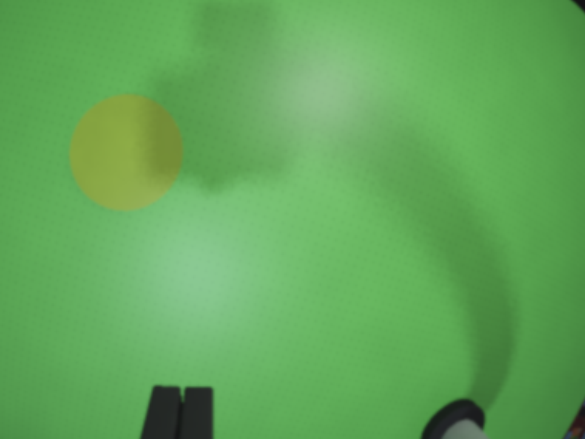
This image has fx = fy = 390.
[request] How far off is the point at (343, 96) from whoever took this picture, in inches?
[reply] 13.6
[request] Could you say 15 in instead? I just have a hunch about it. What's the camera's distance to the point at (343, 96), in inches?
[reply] 13.6
